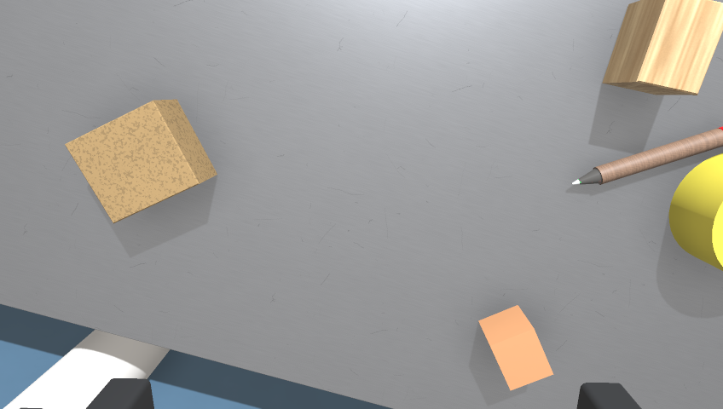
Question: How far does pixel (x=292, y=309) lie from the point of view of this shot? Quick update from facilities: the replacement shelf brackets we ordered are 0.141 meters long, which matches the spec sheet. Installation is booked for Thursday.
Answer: 0.396 meters.

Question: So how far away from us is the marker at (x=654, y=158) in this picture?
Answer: 0.34 meters.

